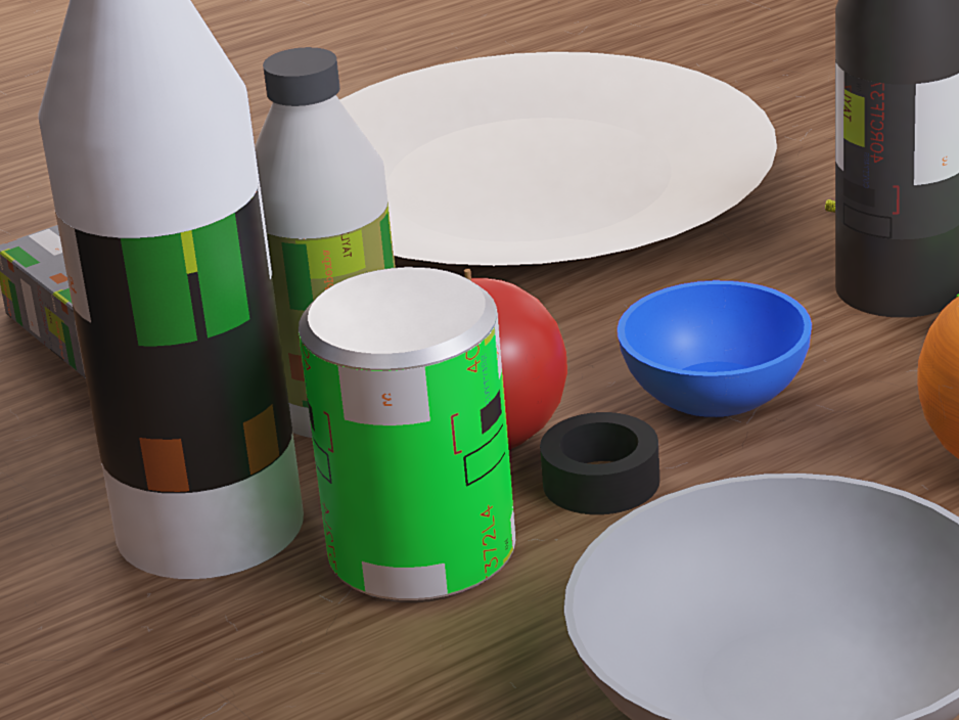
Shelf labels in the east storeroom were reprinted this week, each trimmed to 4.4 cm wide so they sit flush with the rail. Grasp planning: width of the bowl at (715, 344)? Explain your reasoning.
Depth: about 98.6 cm
Opposite edges: (621, 349), (807, 349)
Size in pixels = 807 - 621 = 186 px
Focal length: about 2350 px
Real size = depth * size in pixels / focal length = 98.6 * 186 / 2350 = 7.8 cm
